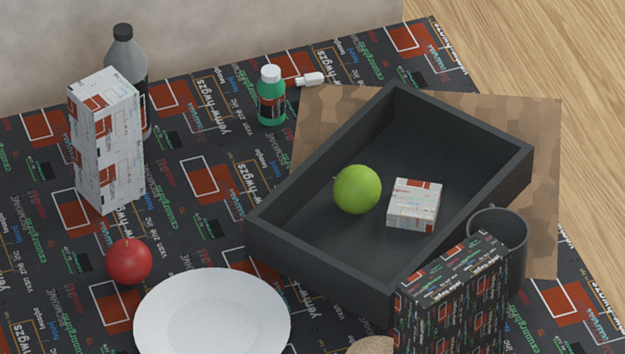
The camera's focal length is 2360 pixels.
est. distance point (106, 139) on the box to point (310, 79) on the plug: 43 cm.
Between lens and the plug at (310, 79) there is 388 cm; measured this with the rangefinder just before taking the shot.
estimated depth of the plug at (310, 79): 388 cm.
